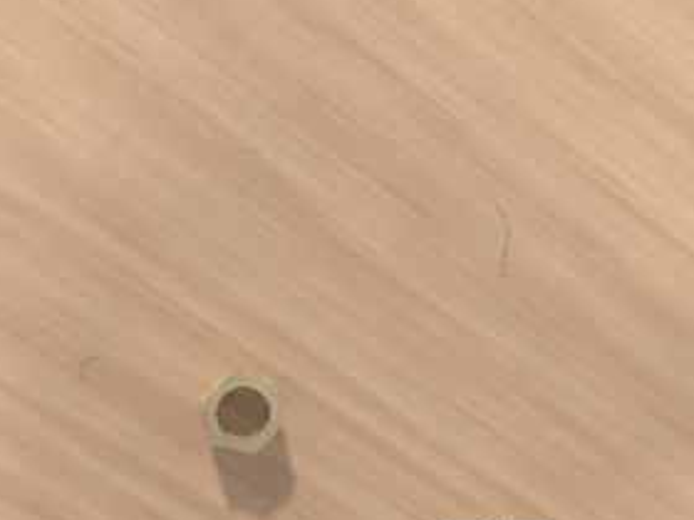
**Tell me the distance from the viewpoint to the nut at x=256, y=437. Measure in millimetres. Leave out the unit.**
152

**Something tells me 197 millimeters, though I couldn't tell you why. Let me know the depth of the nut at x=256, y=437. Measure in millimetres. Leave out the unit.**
152

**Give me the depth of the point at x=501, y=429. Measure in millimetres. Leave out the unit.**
163

